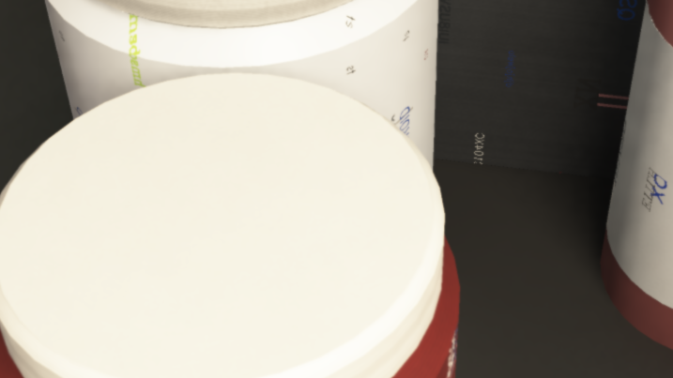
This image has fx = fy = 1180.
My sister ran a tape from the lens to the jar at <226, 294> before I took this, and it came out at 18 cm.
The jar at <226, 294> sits 18 cm from the camera.
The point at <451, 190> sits 34.9 cm from the camera.
